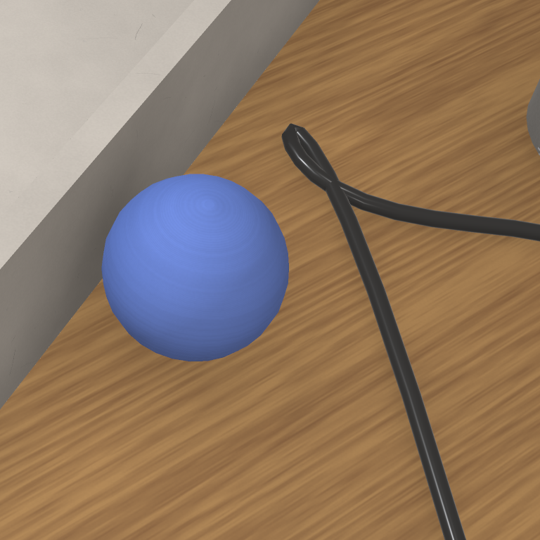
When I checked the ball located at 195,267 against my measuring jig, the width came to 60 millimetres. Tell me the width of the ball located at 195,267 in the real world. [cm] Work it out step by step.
Actual size = 6.0 cm (your figure)
There's nothing to calculate: the width is 6.0 cm.
